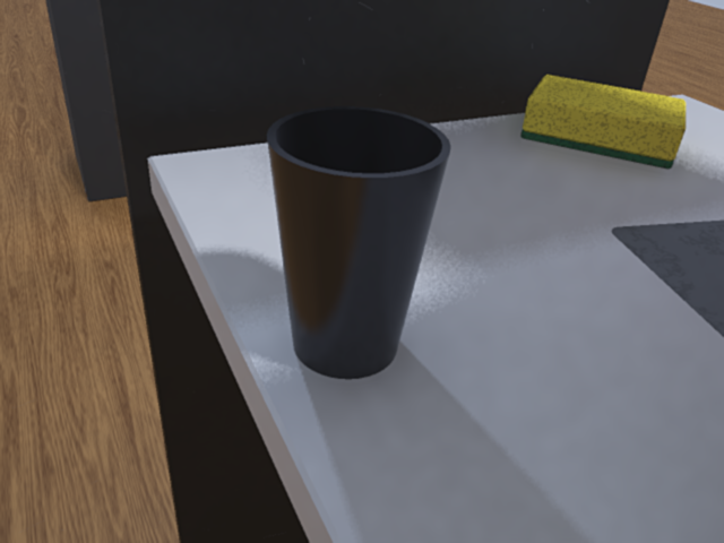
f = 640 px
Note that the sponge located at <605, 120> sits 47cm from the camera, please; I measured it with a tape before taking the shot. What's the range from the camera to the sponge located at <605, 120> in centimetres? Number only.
47
